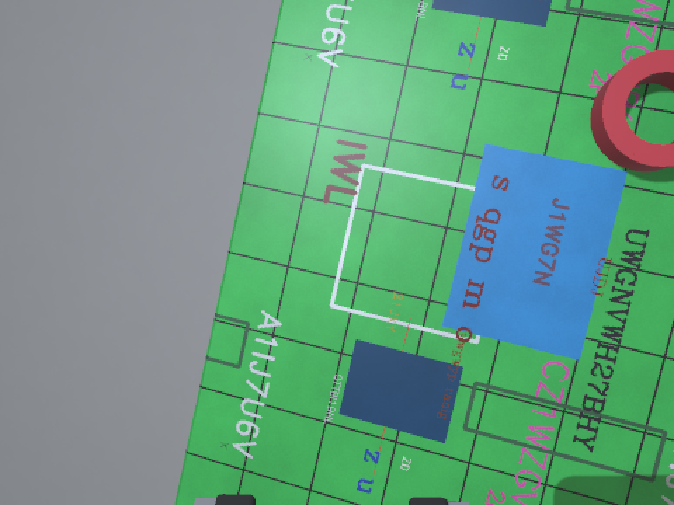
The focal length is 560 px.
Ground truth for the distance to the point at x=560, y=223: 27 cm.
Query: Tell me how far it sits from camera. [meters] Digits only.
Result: 0.27
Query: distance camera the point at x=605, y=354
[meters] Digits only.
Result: 0.268
